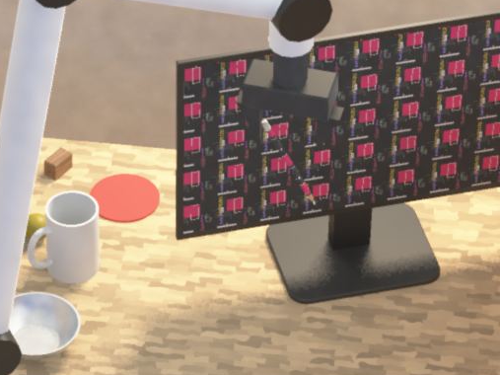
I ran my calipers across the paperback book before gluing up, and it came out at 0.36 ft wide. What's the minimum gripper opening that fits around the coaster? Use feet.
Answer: 0.3 ft.
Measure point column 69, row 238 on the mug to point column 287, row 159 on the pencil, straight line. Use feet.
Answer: 1.4 ft.
